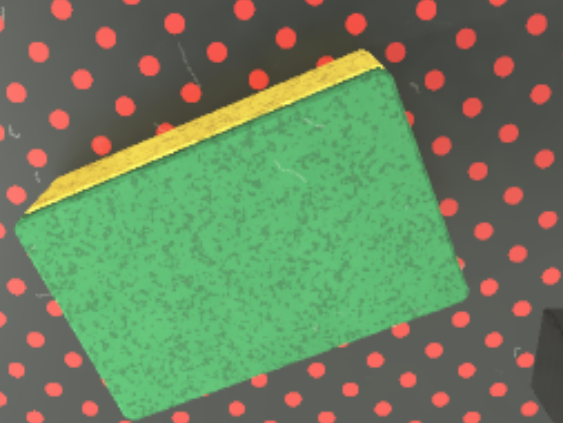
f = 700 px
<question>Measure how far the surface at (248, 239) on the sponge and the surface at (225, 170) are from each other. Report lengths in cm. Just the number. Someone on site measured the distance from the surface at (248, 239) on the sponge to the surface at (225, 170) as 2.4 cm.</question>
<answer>2.4</answer>
